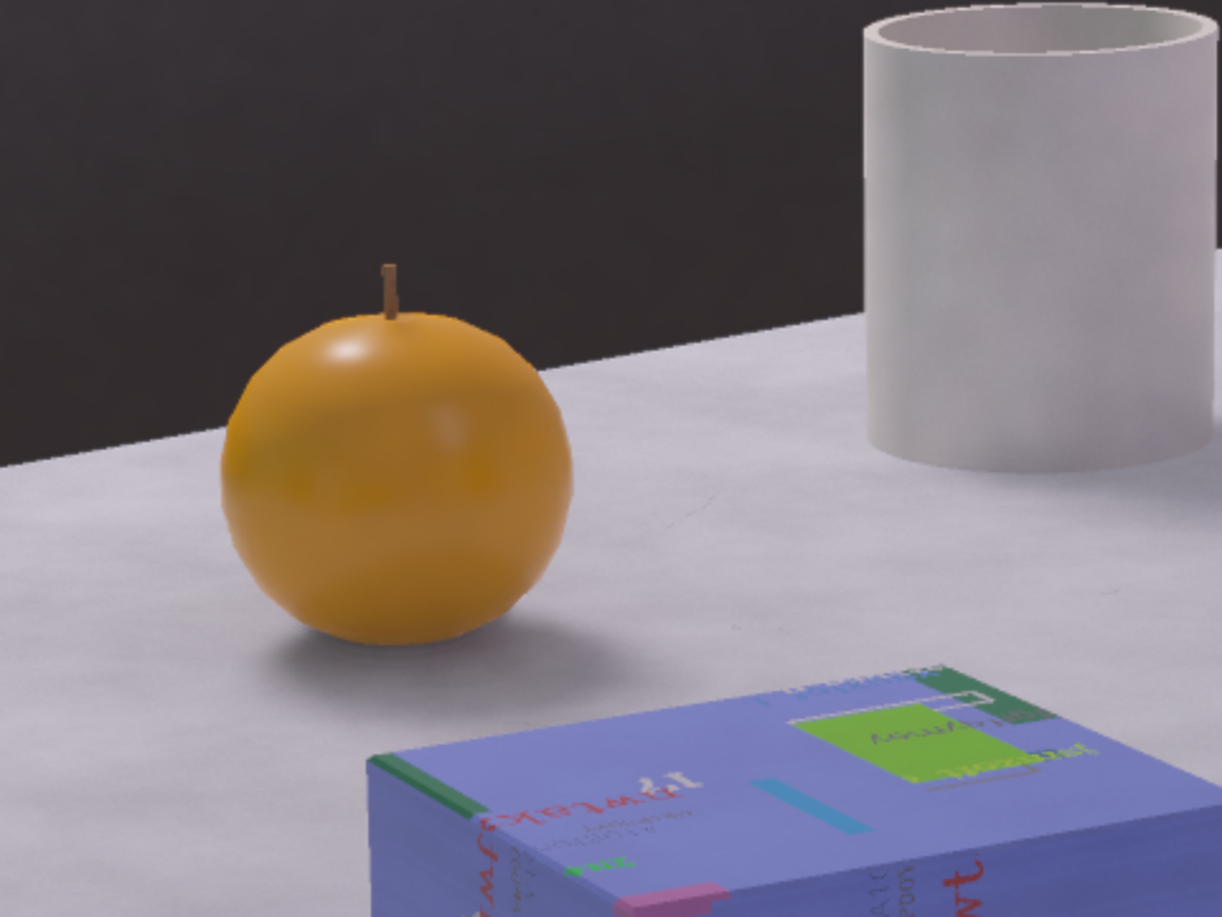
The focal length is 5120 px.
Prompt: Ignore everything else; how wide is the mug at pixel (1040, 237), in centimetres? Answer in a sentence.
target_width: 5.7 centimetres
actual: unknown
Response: In reality, the mug at pixel (1040, 237) is 7.4 centimetres wide.

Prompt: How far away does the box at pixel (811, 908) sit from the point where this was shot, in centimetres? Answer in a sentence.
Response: The box at pixel (811, 908) has a depth from the camera of 70.5 centimetres.

